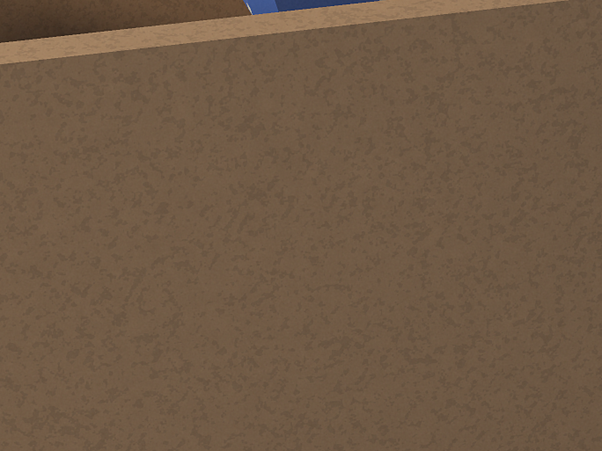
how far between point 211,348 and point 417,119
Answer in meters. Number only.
0.069

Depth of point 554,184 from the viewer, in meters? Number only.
0.49

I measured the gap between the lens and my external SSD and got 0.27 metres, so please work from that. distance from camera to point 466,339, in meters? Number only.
0.504

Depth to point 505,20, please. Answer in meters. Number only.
0.468

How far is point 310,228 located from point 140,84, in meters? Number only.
0.053

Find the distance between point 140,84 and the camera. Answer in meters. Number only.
0.453

